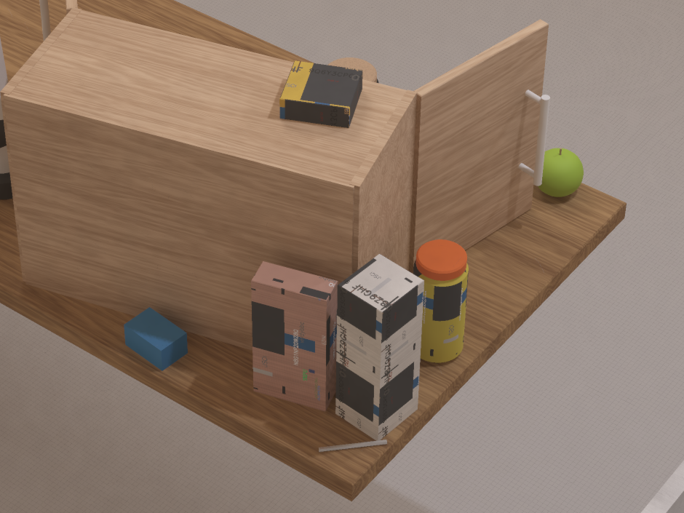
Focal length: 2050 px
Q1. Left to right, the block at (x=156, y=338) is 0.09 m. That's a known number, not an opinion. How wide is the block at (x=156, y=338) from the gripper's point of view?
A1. 0.09 m wide.

